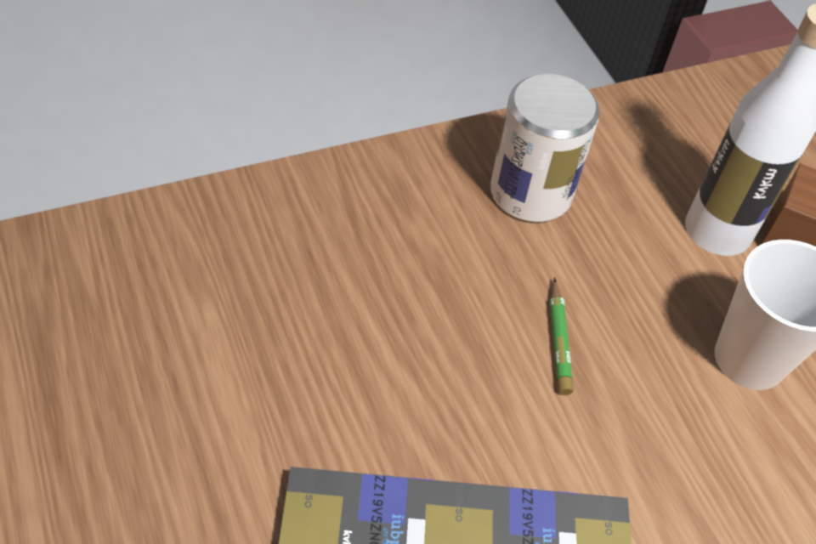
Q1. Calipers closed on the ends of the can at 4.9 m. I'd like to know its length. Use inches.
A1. About 4.9 in, going by the photo. Is 4.9 m a typo?

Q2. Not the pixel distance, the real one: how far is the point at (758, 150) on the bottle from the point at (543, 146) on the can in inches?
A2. Approx. 6.4 in

